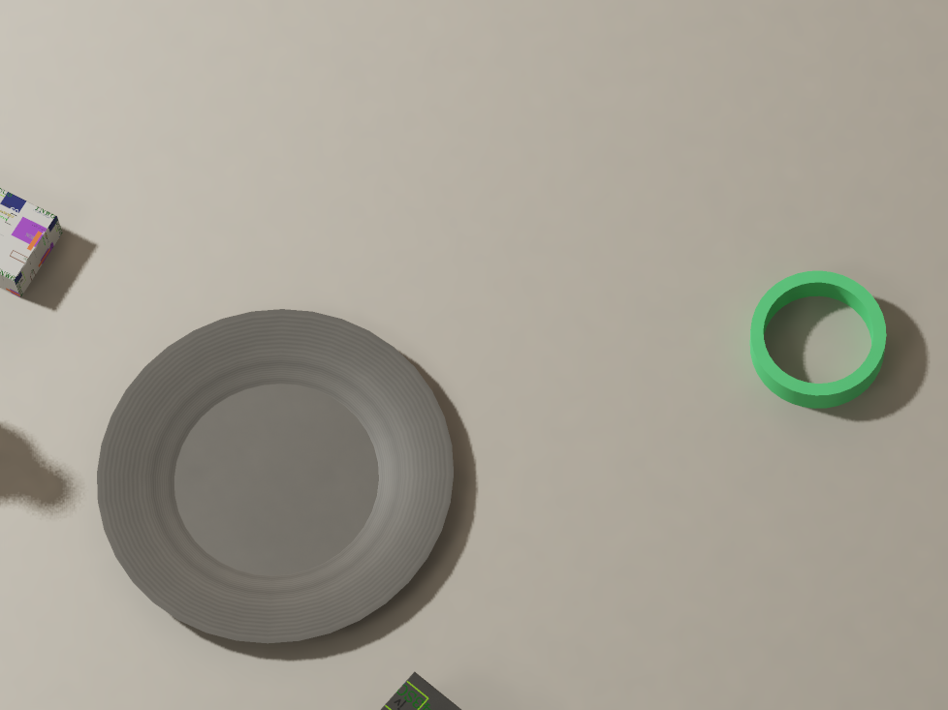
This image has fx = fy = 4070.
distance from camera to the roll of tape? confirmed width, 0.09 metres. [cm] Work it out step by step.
True size = 9.0 cm (from the question)
Edges: (750, 339), (885, 339)
Apparent size = 885 − 750 = 135 px
Distance = focal length × true size ÷ apparent size = 4070 × 9.0 ÷ 135 = 271.3 cm
